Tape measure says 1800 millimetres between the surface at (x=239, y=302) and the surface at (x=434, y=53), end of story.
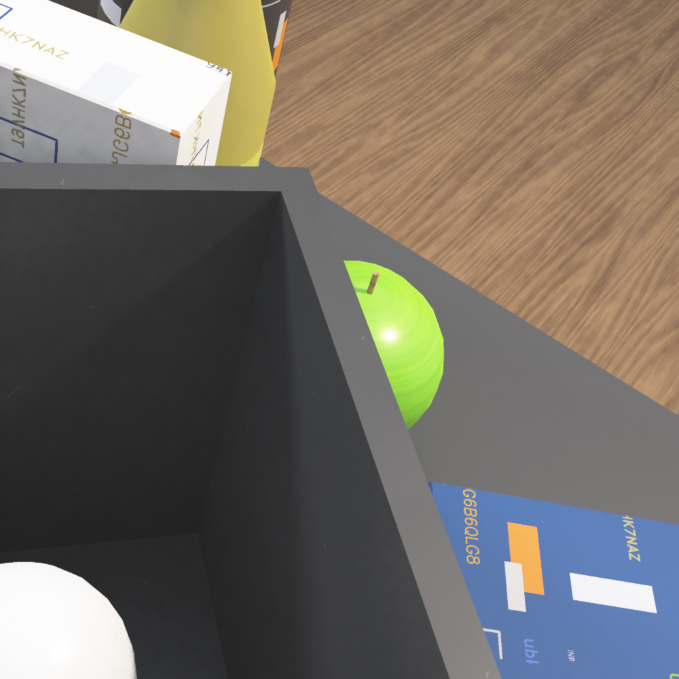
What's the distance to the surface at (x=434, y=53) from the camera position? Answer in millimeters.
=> 1965 millimetres
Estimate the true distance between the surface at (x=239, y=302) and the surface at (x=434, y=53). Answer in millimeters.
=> 1800 millimetres
